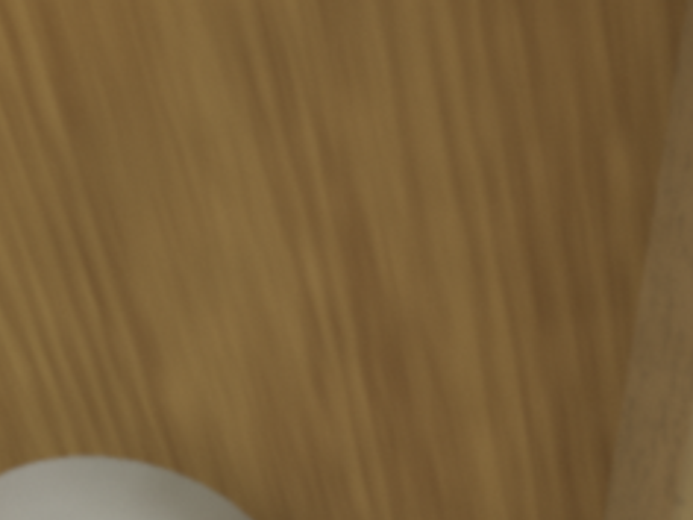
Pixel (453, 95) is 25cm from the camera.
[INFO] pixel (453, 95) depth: 25cm
